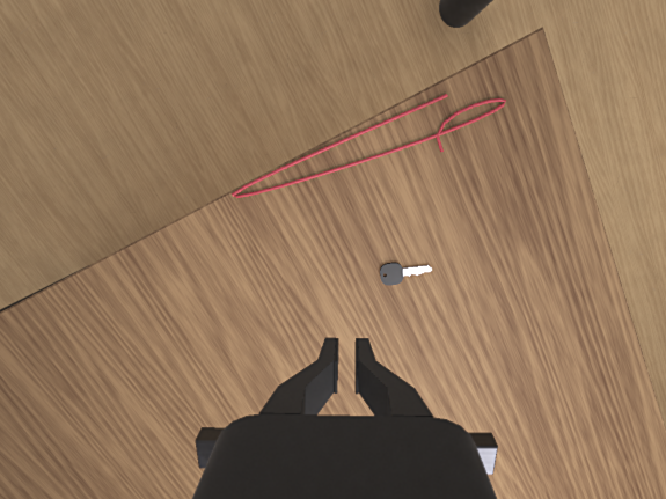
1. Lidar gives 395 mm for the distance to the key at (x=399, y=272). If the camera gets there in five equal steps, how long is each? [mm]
79 mm
